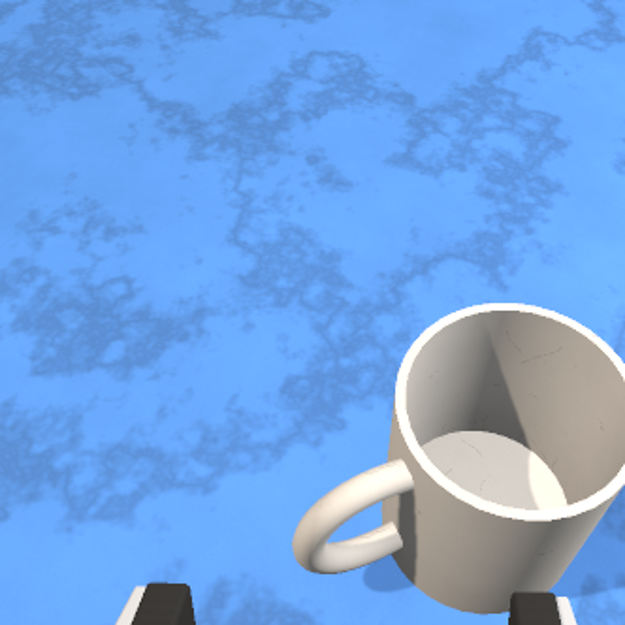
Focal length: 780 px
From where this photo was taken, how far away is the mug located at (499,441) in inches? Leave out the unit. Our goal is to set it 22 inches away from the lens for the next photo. 12
